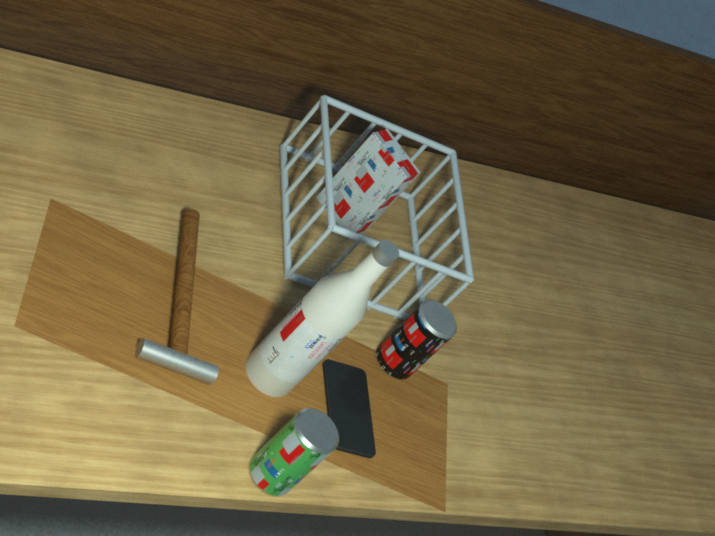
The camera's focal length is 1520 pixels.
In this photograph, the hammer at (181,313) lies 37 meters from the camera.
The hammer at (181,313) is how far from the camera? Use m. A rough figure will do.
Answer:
About 2 meters, going by the photo. Is 37 meters a typo?
